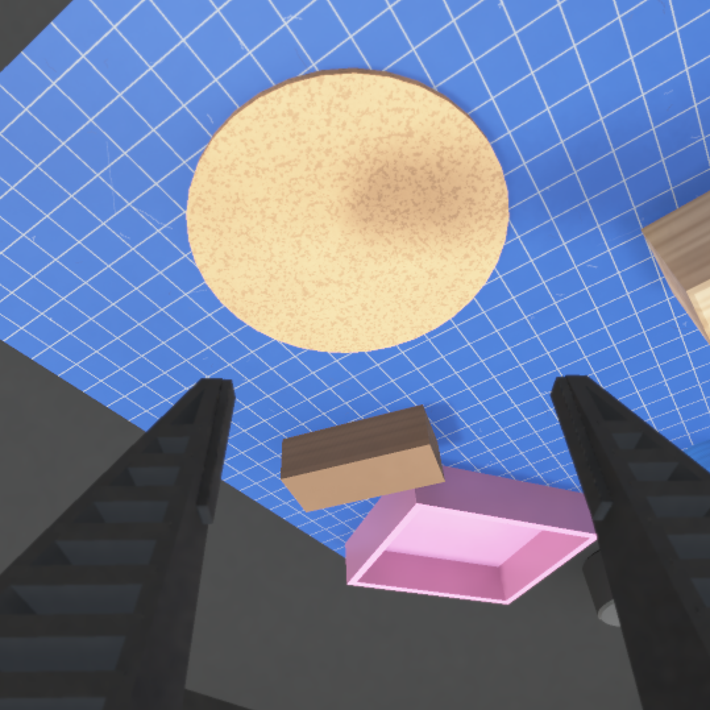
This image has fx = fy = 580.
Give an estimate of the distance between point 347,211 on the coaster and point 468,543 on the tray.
22.6 cm
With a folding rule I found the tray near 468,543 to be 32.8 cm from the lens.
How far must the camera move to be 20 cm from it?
12.8 cm
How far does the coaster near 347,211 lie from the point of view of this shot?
17.3 cm
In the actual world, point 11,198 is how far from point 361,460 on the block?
15.2 cm
